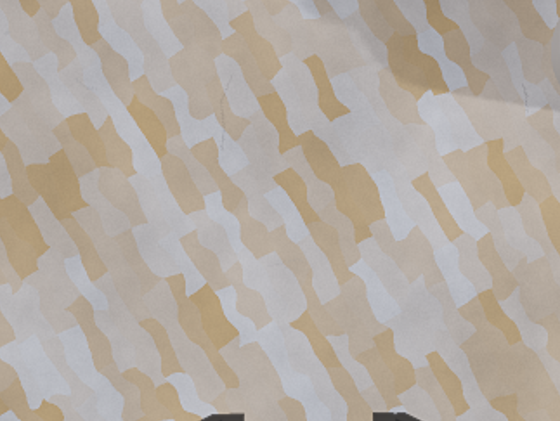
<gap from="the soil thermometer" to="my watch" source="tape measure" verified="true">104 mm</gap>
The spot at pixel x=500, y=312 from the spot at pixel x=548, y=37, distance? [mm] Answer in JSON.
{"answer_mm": 128}
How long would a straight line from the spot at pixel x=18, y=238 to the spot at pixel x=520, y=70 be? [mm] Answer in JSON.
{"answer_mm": 242}
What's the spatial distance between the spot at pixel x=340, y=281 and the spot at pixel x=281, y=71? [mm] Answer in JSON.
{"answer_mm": 99}
